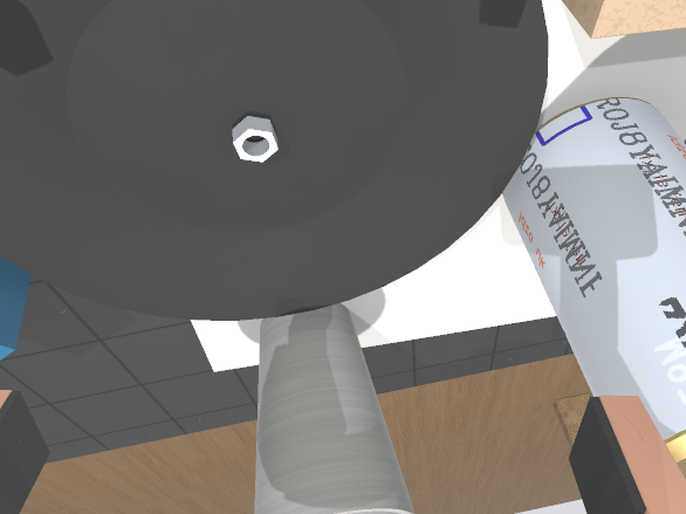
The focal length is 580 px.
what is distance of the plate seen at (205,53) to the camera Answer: 16.8 centimeters
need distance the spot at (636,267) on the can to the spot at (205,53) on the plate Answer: 14 centimeters
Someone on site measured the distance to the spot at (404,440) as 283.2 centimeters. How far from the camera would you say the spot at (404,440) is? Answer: 283.2 centimeters
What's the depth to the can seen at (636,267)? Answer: 18 centimeters
